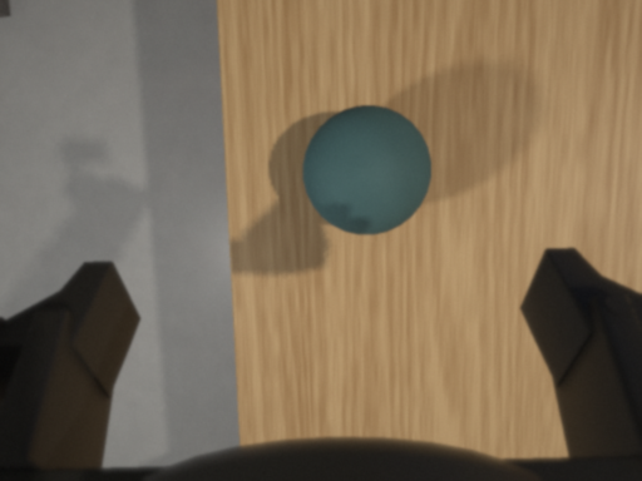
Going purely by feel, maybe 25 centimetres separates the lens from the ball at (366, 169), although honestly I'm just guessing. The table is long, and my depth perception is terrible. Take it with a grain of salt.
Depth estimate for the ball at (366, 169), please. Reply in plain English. 20 centimetres.
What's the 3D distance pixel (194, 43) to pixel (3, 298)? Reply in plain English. 98 centimetres or so.
